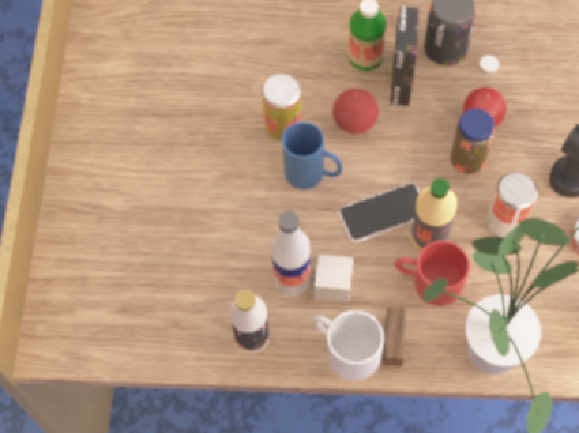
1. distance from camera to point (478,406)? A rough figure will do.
It's about 8 ft away.
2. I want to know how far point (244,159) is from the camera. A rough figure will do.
It's 6 ft away.
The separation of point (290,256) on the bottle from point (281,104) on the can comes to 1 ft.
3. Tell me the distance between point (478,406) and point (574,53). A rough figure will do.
3 ft
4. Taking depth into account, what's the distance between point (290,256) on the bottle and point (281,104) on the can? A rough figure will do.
You said it's 1 ft.
